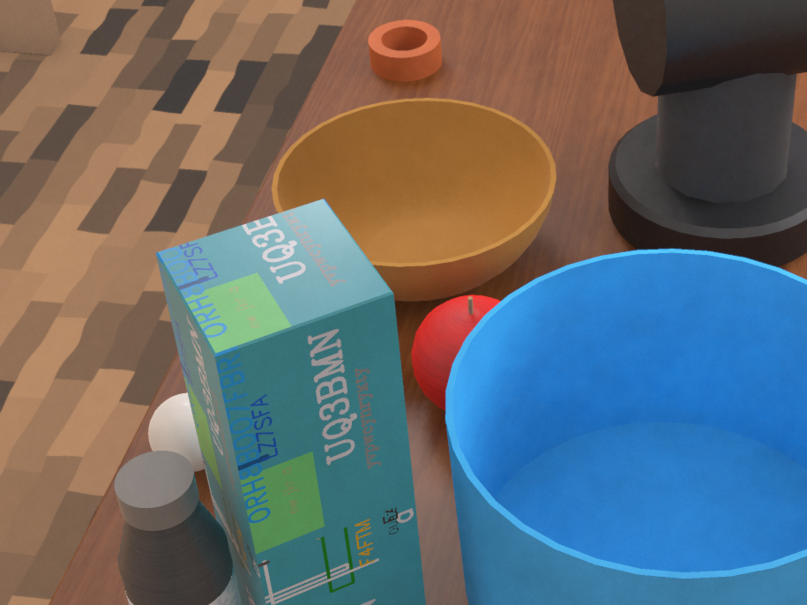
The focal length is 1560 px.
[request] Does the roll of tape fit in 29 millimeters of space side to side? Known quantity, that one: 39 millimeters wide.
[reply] No
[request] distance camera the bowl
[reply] Roughly 776 millimeters
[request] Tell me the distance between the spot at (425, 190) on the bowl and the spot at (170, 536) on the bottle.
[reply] Roughly 319 millimeters
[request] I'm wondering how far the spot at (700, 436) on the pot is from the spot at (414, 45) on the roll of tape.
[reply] Roughly 342 millimeters
